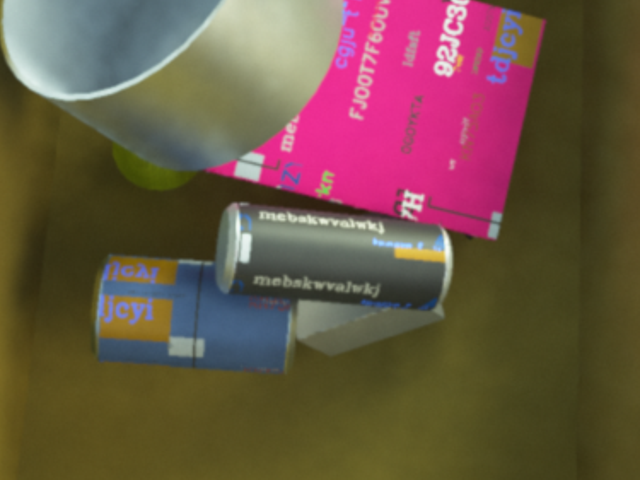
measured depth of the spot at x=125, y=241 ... 798 millimeters
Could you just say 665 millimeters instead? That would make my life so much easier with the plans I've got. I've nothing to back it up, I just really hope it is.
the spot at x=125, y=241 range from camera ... 798 millimeters
